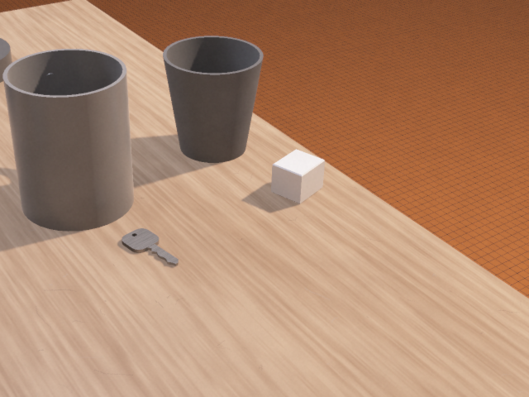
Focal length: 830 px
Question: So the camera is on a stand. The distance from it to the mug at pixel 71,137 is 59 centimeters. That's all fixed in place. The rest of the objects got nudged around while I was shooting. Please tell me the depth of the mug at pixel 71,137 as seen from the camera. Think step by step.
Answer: Depth = 59.0 cm (from the question)
So the depth is 59.0 cm.
